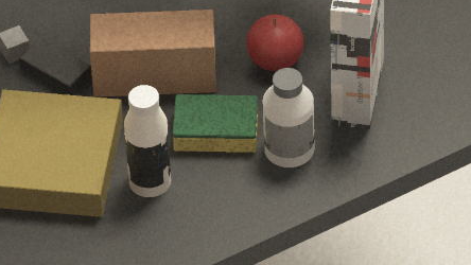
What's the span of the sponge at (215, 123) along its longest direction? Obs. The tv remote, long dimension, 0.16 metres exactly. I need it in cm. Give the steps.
Depth ≈ 332.6 cm
Edge pixels: (174, 122), (257, 124)
Size in the image = √((257 - 174)² + (124 - 122)²) = 83 px
Focal length ≈ 3240 px
Real size = depth × size in the image / focal length = 332.6 × 83 / 3240 = 8.5 cm
